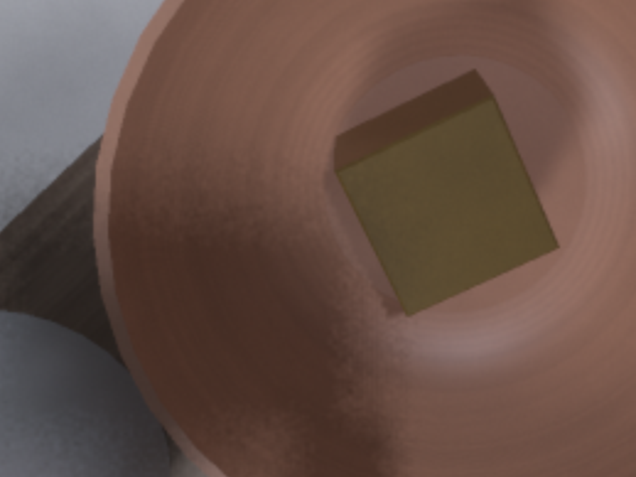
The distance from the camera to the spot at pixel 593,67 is 27.7 cm.
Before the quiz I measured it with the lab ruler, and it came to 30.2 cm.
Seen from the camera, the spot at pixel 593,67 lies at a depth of 30.2 cm.
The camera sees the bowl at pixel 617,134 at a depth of 30.7 cm.
